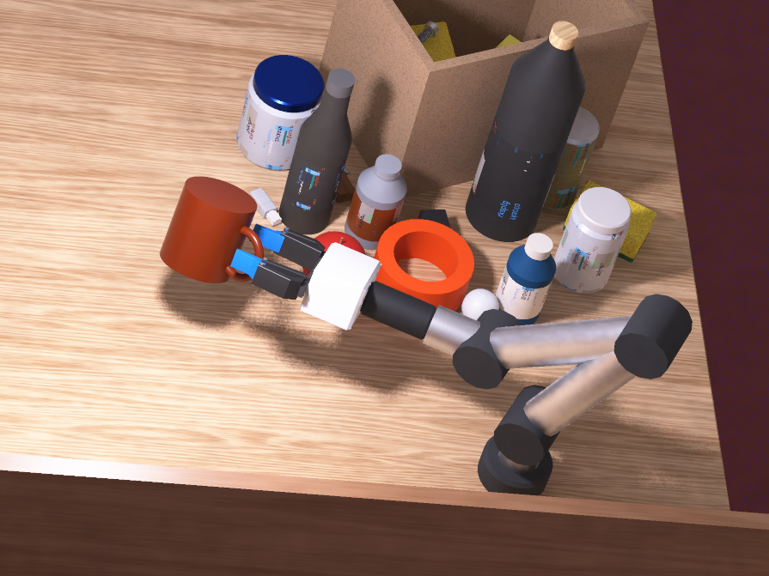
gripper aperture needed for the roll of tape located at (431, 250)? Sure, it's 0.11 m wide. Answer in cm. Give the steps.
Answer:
Actual size: about 11.0 cm (given)
Answer: 11.0 cm
